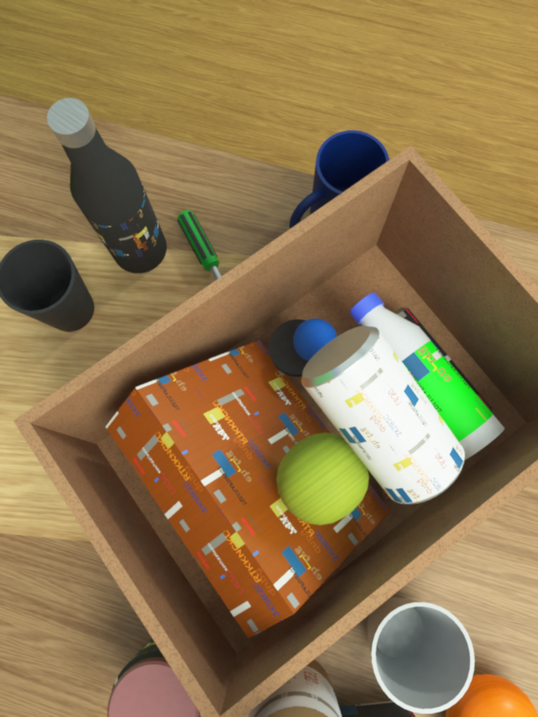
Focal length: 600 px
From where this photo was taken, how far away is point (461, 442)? 50.4 centimeters
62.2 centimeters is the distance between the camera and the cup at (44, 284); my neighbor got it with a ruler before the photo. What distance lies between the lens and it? 62.2 centimeters
